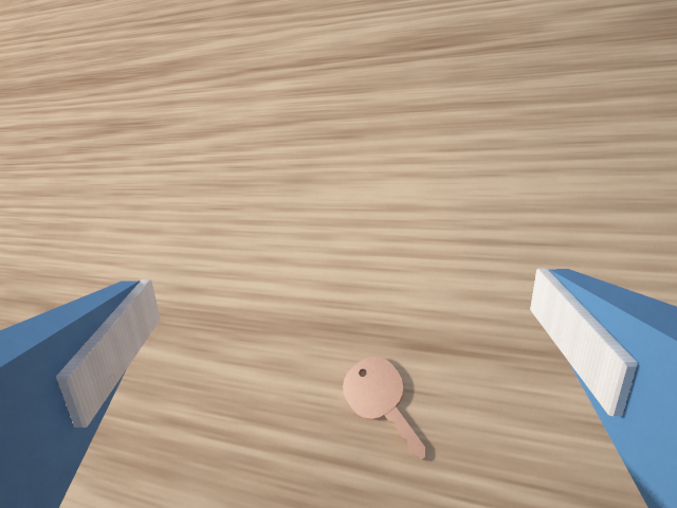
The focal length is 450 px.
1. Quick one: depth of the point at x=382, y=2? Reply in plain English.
Roughly 38 cm.
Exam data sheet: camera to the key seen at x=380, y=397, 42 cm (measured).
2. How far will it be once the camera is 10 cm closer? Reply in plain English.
Going by the figure you gave, it's 32 cm.
